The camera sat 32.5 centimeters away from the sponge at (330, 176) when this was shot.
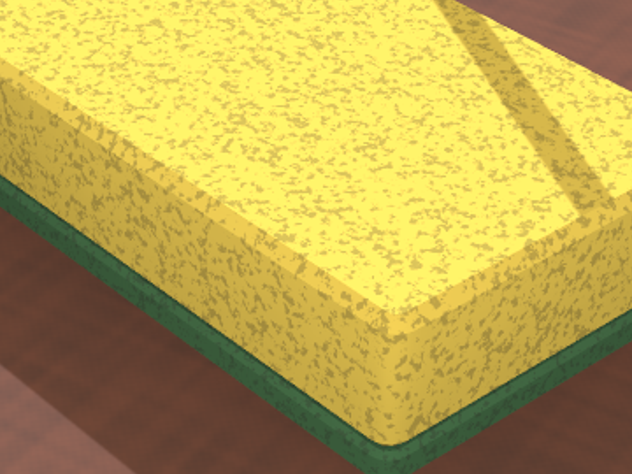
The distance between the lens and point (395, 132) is 33.6 centimeters.
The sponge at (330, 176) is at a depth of 32.5 centimeters.
